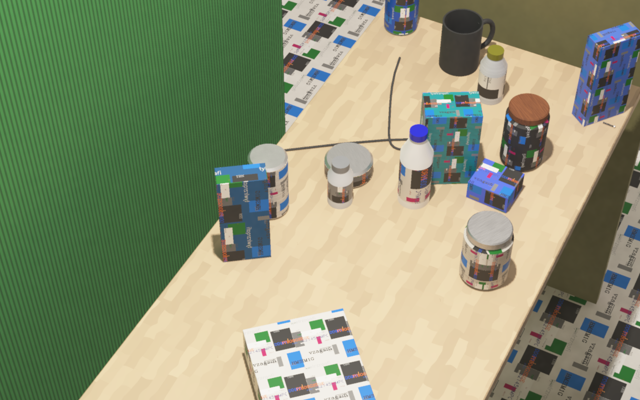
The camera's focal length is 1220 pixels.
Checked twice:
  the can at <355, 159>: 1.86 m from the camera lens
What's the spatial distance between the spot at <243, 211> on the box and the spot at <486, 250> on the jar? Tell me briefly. 0.34 m
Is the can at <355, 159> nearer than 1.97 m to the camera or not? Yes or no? yes
